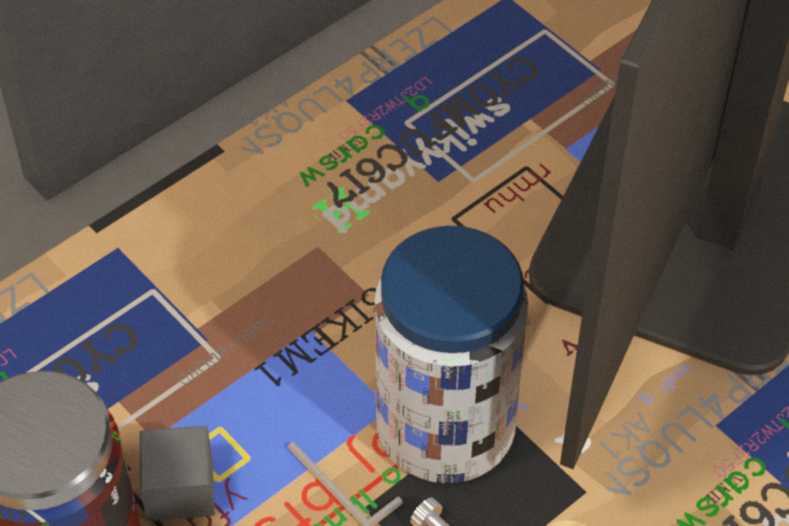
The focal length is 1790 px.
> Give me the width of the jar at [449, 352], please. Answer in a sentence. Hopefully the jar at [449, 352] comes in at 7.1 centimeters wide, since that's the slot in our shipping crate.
The physical width of the jar at [449, 352] comes out to 8 centimeters.
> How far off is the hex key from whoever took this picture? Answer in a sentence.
The camera is separated from the hex key by 104.3 centimeters.
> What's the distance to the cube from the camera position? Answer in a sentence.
The cube is at a depth of 101.2 centimeters.
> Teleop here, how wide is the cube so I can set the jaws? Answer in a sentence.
Measured across, the cube comes to 4.1 centimeters.
